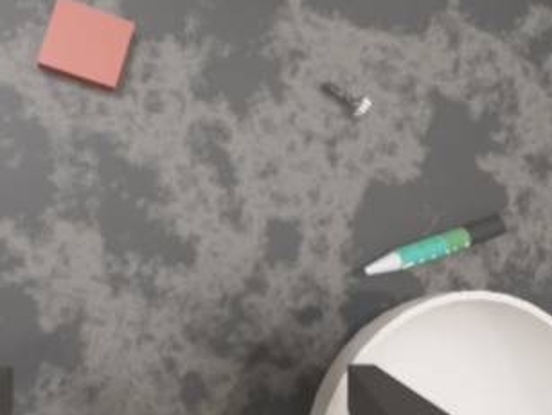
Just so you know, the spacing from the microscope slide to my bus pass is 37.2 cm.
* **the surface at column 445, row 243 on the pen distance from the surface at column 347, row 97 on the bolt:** 8.7 cm
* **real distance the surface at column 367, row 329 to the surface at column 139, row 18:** 16.7 cm
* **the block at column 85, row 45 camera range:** 23.3 cm
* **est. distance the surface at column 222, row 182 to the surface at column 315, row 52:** 7.9 cm
